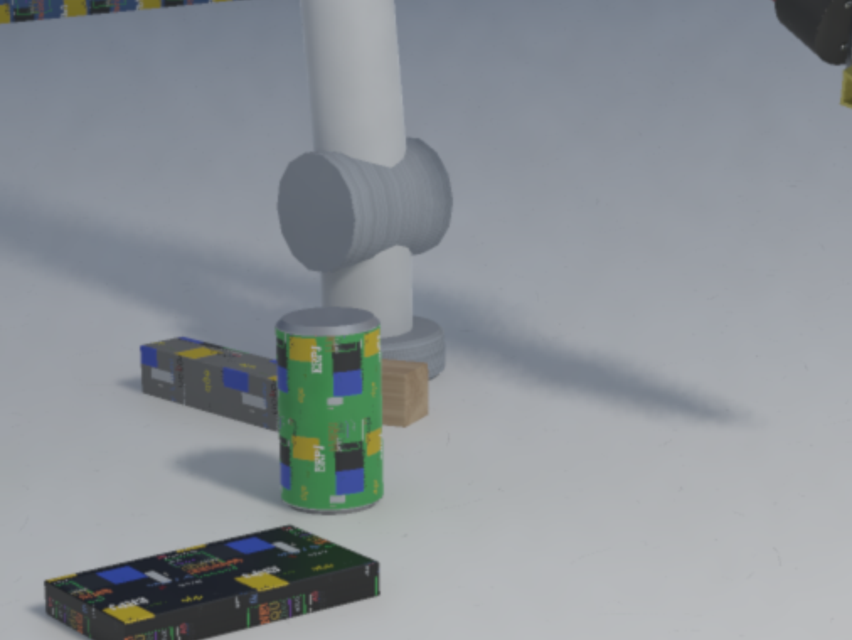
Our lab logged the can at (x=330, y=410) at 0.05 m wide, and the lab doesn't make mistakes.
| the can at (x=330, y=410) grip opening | 0.05 m |
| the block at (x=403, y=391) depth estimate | 1.35 m |
